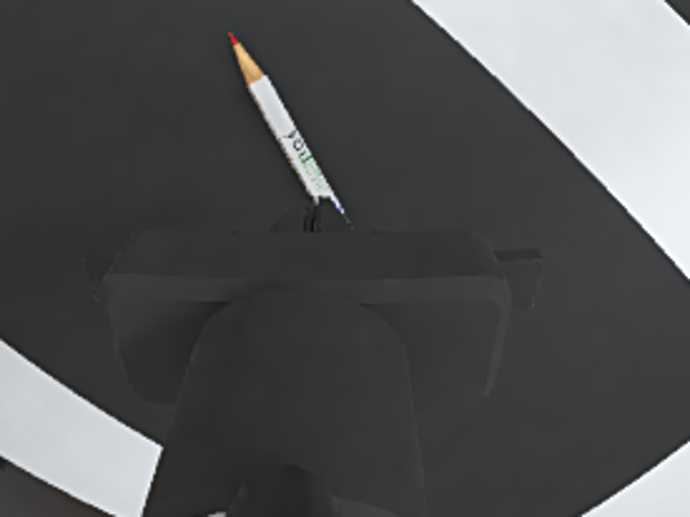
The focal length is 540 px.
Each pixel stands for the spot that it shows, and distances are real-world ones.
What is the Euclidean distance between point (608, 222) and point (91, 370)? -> 32.6 centimeters
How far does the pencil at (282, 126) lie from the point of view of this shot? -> 22.9 centimeters
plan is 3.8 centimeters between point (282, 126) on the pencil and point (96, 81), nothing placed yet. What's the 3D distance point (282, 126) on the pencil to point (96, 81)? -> 9.4 centimeters
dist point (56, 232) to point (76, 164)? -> 4.7 centimeters
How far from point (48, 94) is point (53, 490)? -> 251.3 centimeters
